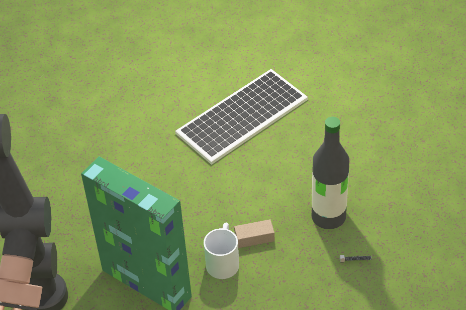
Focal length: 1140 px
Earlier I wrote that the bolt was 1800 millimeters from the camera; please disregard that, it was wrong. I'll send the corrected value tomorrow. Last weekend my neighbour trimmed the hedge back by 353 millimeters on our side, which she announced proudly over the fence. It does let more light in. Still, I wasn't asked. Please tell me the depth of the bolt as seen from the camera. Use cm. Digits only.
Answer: 242
